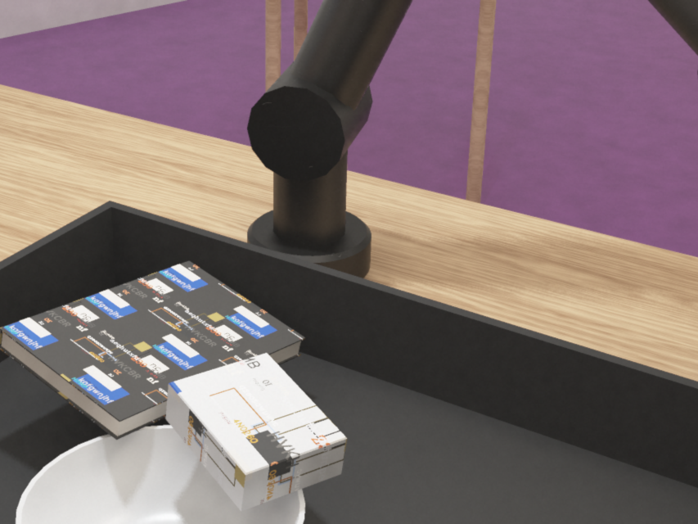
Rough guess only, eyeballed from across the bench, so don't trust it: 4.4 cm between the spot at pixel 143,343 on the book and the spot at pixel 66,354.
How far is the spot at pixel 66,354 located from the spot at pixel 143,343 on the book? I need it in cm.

5.4

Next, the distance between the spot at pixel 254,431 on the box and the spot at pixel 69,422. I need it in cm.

19.4

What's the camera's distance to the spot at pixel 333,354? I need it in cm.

104

